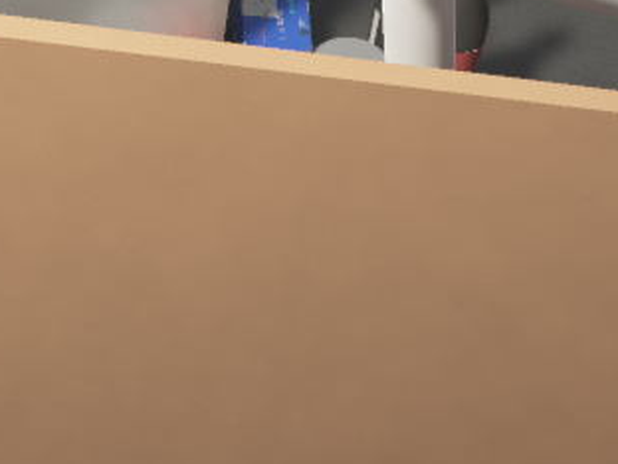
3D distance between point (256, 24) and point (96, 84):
57 cm
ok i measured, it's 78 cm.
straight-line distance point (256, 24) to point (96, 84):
78 cm
